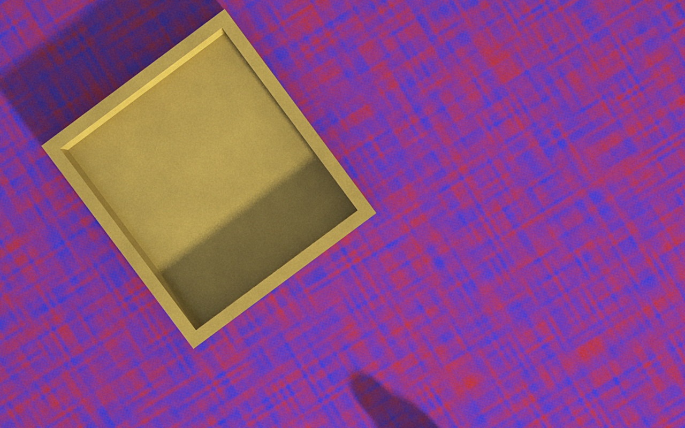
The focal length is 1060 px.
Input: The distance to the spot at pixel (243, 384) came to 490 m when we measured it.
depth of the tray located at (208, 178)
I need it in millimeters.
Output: 483 mm
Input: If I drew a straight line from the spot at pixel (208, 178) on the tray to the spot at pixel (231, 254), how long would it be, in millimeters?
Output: 36 mm
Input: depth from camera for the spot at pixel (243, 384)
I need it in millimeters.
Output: I think there's been a mix-up: it looks like 489 mm, not 490 m.
